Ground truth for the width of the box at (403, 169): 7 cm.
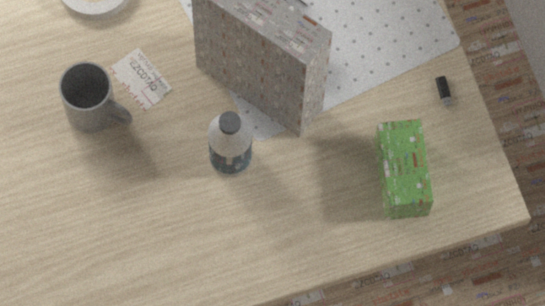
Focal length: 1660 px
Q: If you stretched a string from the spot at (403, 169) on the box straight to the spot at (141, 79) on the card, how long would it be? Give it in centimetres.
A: 42
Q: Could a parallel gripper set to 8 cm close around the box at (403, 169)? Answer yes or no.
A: yes
